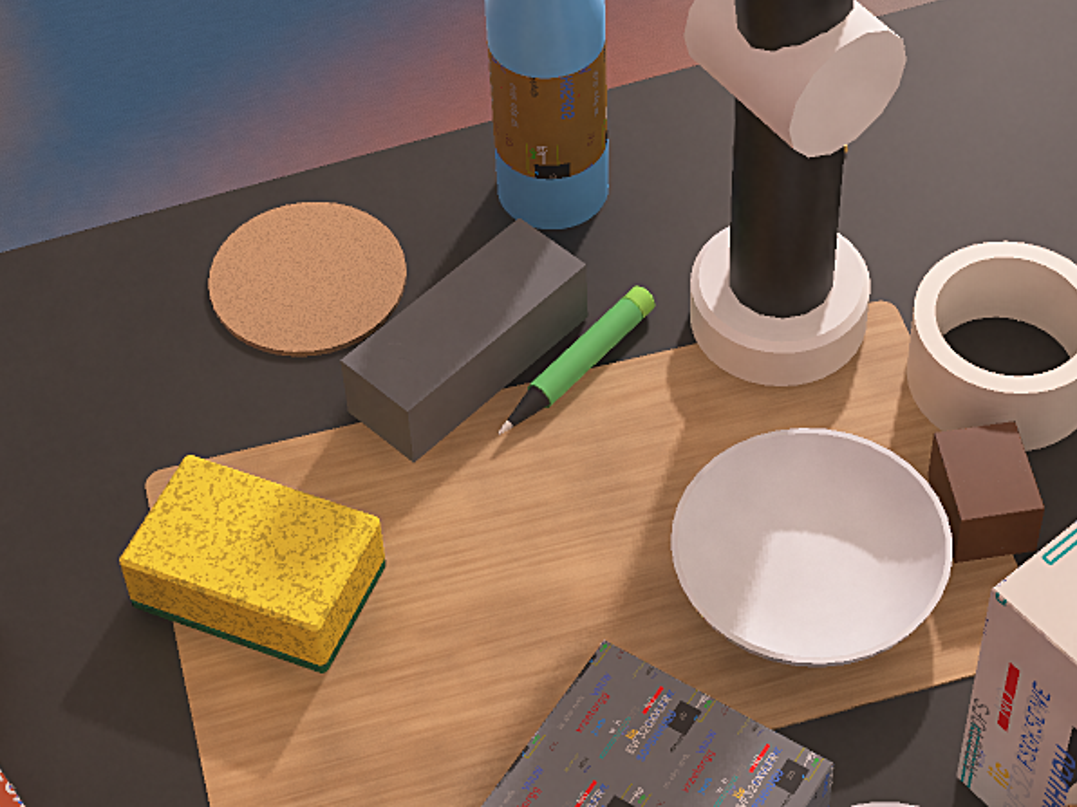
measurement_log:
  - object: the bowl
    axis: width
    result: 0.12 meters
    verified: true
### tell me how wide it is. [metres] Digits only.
0.12

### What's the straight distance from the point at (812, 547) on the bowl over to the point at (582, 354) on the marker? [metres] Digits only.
0.14

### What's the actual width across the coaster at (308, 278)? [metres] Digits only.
0.09

